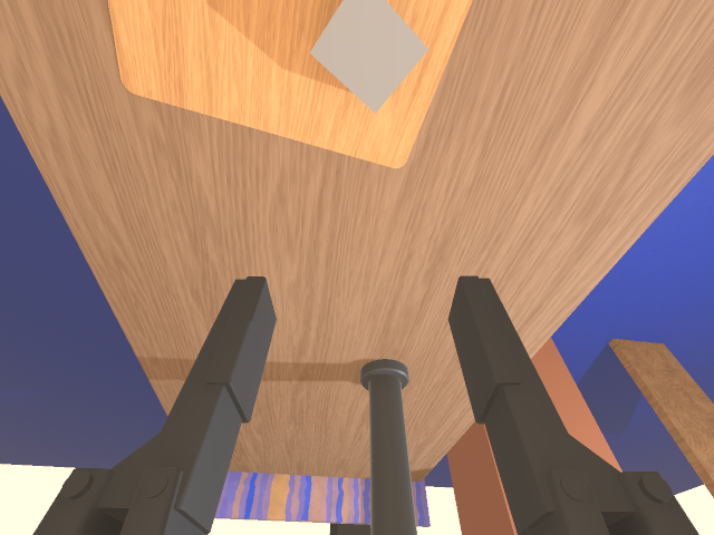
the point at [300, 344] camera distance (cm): 56
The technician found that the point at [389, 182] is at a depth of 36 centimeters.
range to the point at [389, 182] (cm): 36
